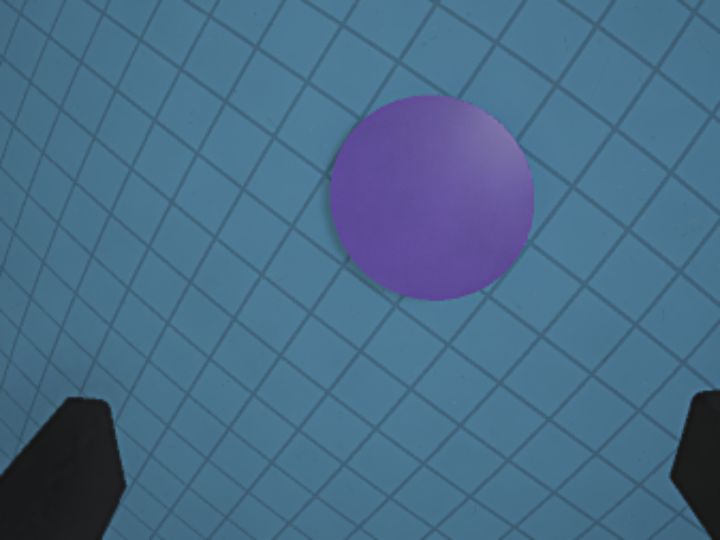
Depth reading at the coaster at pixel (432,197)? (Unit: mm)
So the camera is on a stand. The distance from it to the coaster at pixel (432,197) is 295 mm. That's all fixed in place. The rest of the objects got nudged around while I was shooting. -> 295
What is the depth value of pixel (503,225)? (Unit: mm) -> 289
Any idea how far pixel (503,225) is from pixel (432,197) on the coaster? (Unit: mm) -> 36
